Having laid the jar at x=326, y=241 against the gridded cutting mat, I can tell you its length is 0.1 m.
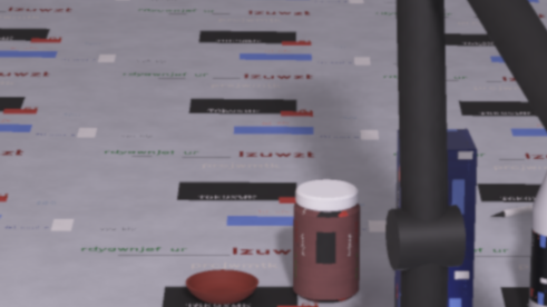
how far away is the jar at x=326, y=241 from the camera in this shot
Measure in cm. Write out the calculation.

True span: about 10.0 cm (as stated)
Opposite edges: (326, 180), (326, 303)
Apparent span = 303 - 180 = 123 px
Focal length: about 2460 px
Depth = focal length * true span / apparent span = 2460 * 10.0 / 123 = 200.0 cm
